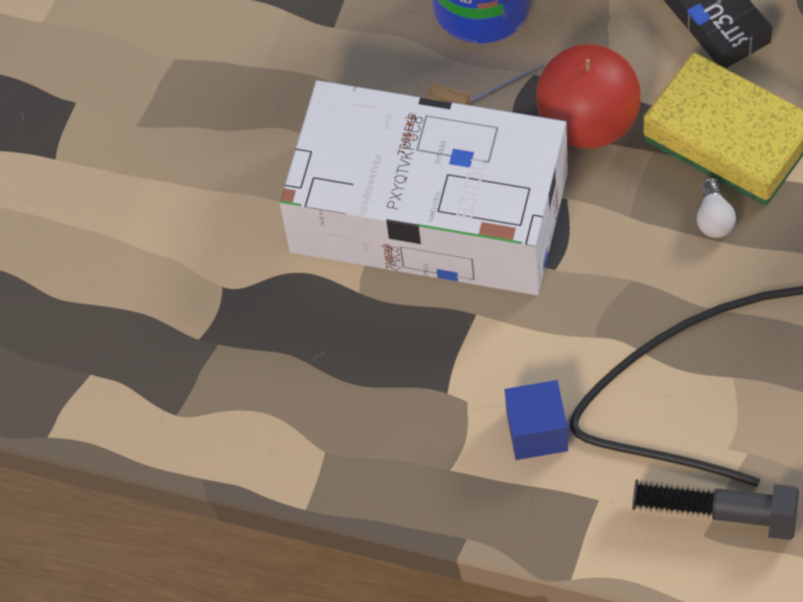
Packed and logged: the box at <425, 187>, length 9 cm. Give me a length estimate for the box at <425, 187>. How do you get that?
Actual size ≈ 9.0 cm (from the question)
No estimate is needed, so the answer is 9.0 cm.
